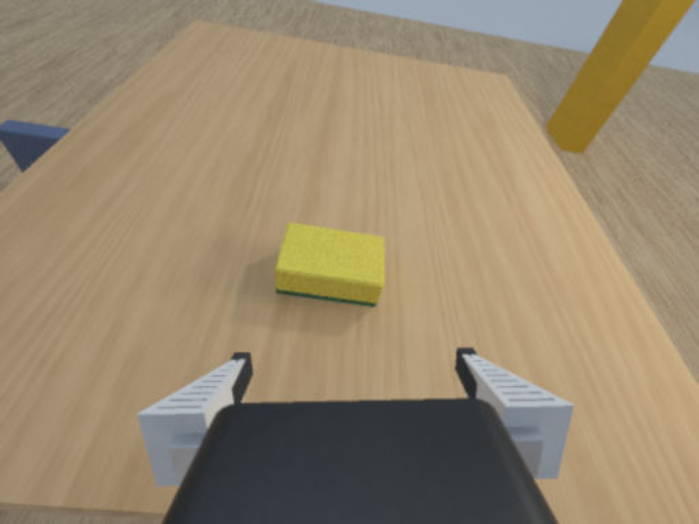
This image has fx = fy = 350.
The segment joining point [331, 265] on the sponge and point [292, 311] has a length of 5.5 centimetres.
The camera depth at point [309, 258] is 31.5 centimetres.
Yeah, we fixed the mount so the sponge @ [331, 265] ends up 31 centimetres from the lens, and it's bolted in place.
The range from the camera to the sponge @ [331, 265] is 31 centimetres.
